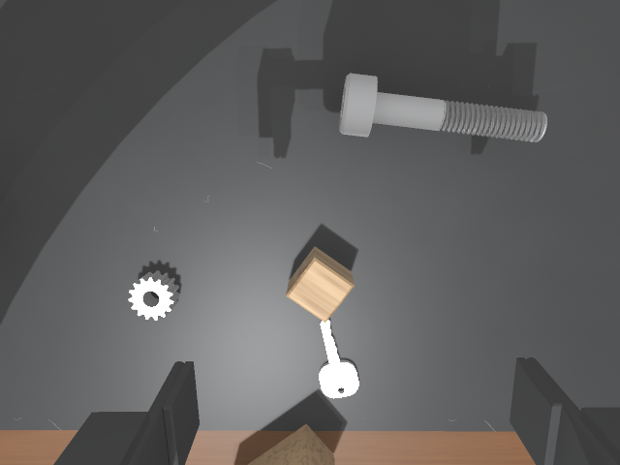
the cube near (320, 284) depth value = 24.6 centimeters
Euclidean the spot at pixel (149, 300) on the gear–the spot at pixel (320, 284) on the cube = 10.4 centimeters
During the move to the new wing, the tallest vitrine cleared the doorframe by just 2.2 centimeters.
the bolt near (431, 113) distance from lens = 22.9 centimeters
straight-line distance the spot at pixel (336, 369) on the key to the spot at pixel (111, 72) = 21.4 centimeters
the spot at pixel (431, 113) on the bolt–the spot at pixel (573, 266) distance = 12.9 centimeters
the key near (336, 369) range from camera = 28.2 centimeters
